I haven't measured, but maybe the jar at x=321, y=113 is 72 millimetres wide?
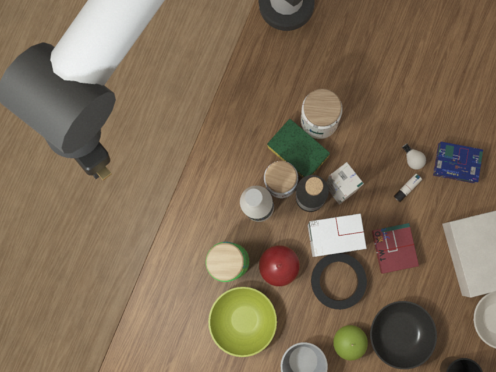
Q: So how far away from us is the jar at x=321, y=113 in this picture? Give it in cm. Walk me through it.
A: Physical size ≈ 7.3 cm
Endpoints: (302, 107), (339, 119)
Size in the image = √((339 - 302)² + (119 - 107)²) = 39 px
Focal length ≈ 700 px
Distance from the camera = focal length · physical size / size in the image = 700 · 7.3 / 39 = 131.0 cm
